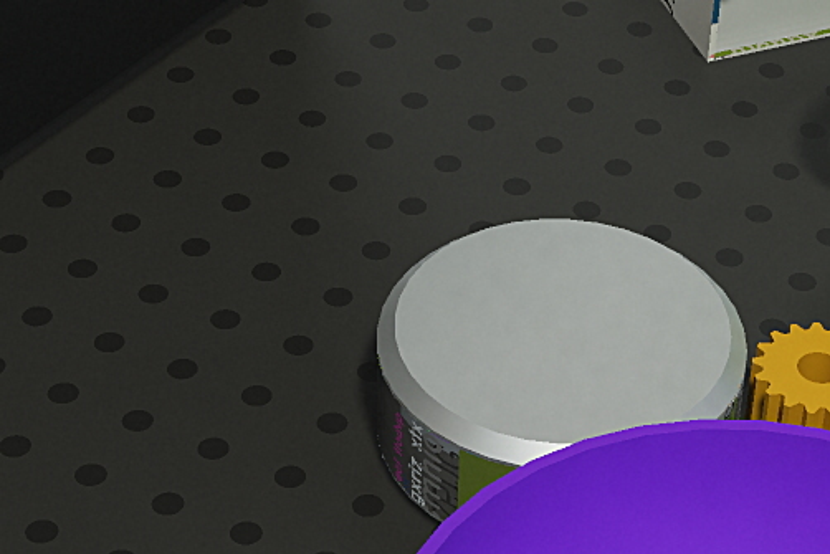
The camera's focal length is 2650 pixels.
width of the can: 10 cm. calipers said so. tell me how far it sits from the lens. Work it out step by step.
Real span ~ 10.0 cm, as given
Endpoints: (377, 405), (717, 287)
Span in pixels = sqrt((717 - 377)**2 + (405 - 287)**2) = 360 px
Depth = focal length * real span / span in pixels = 2650 * 10.0 / 360 = 73.6 cm
